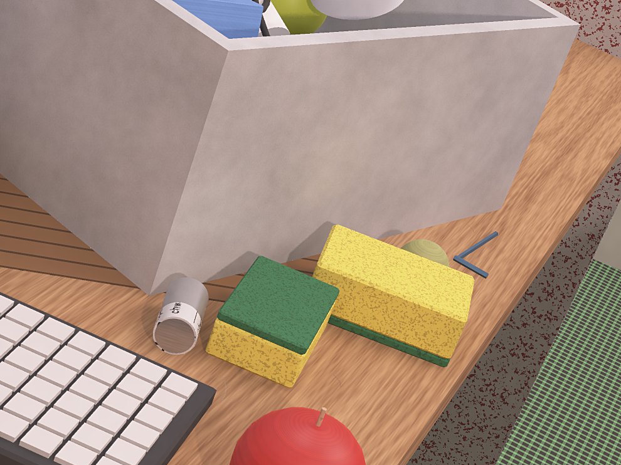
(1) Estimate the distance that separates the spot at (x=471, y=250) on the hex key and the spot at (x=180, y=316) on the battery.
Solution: 0.331 m
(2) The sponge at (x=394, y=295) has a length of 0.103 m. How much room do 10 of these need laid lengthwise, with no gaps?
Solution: 1.03 m
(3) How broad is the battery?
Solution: 0.026 m
